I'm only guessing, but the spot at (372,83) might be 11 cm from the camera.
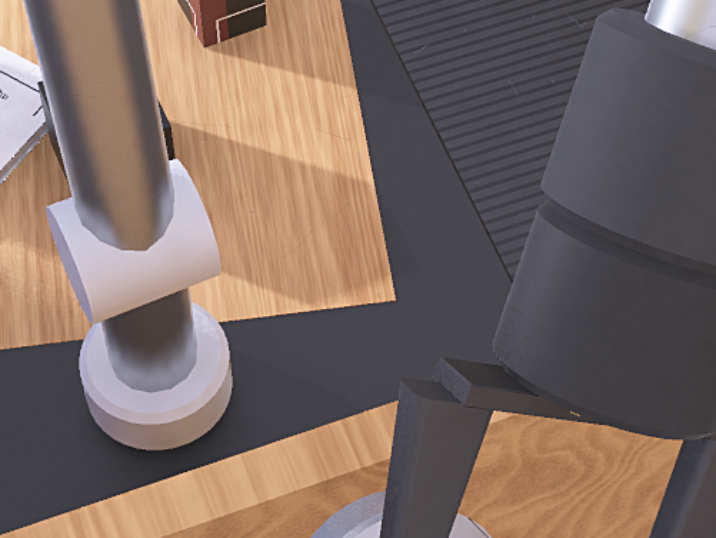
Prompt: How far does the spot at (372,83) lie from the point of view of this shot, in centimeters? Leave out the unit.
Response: 105.2

